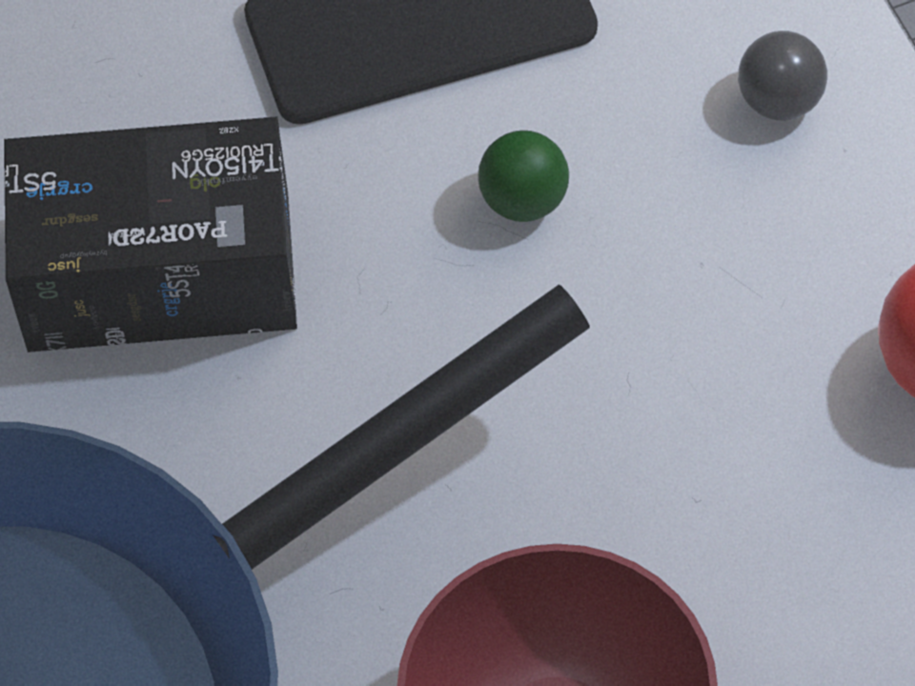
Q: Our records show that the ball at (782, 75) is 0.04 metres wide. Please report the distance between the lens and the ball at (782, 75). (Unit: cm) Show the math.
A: True size = 4.0 cm, as given
Endpoints: (751, 43), (814, 107)
Size in the image = sqrt((814 - 751)**2 + (107 - 43)**2) = 90 px
Focal length ~ 3020 px
Depth = focal length * true size / size in the image = 3020 * 4.0 / 90 = 134.2 cm
